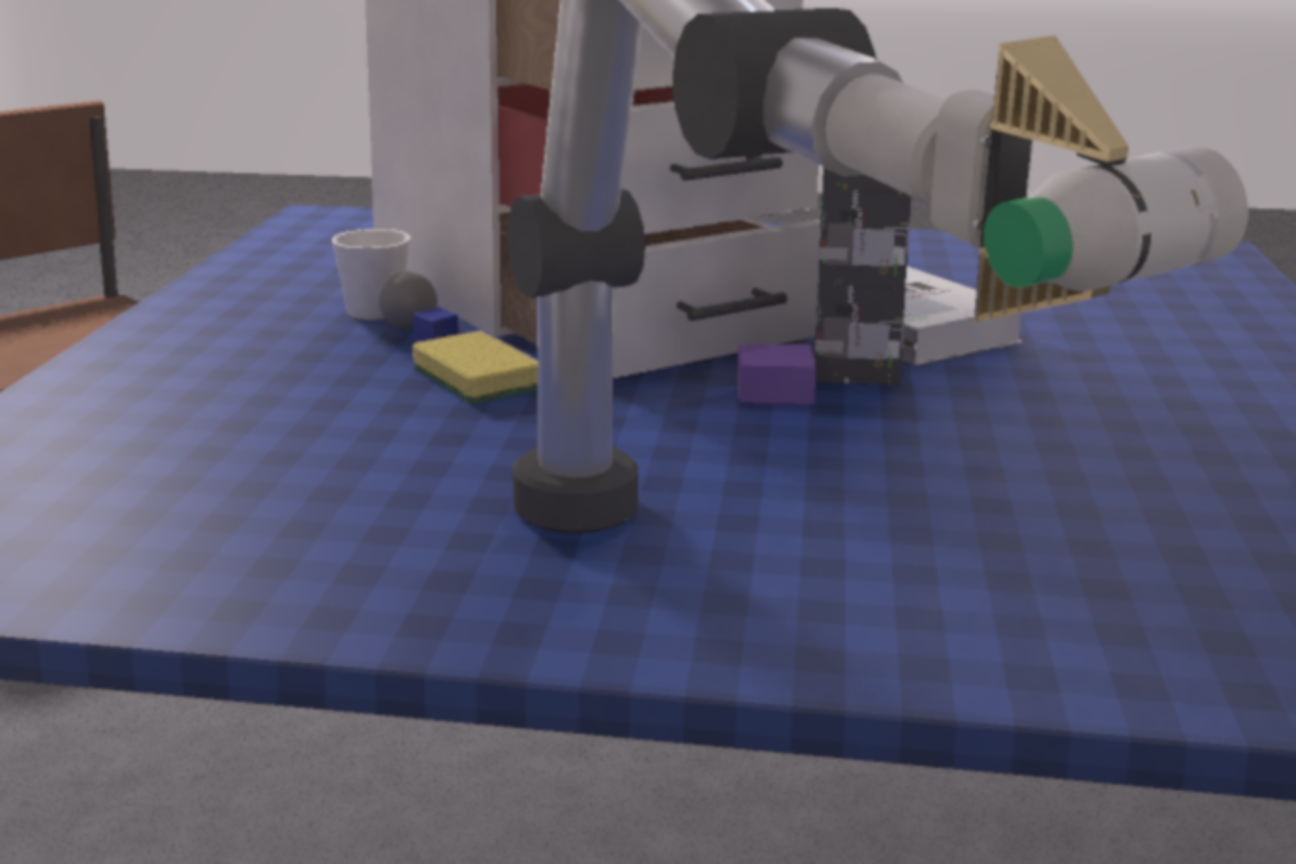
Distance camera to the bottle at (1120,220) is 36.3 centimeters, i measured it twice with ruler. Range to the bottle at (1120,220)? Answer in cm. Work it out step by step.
Depth = 36.3 cm (your figure)
There's nothing to calculate: the depth is 36.3 cm.
